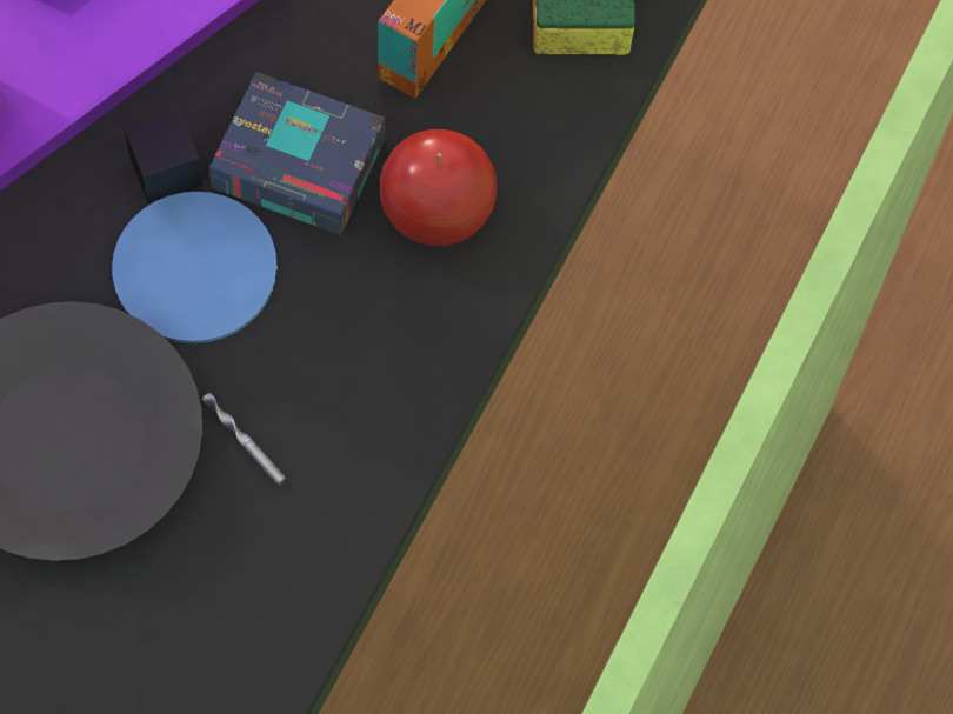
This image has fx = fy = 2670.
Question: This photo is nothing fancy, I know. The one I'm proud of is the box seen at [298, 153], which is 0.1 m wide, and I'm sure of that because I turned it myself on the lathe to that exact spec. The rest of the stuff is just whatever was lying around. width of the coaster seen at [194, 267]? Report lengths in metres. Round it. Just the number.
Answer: 0.1

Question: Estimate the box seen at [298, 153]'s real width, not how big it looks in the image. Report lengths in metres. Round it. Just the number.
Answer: 0.1

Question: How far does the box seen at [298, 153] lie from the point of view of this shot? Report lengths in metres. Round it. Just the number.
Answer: 1.8

